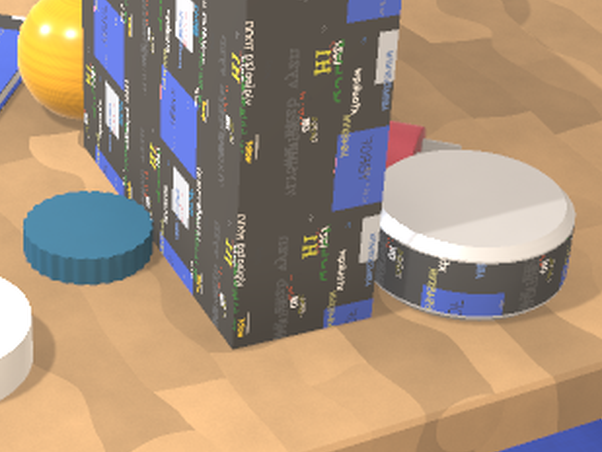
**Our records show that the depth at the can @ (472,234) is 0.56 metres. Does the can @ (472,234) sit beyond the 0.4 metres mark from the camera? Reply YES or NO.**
YES

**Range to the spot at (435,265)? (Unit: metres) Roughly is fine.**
Depth: 0.56 metres.

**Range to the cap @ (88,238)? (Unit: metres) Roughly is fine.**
It's 0.58 metres away.

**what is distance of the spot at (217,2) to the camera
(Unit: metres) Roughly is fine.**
It's 0.5 metres away.

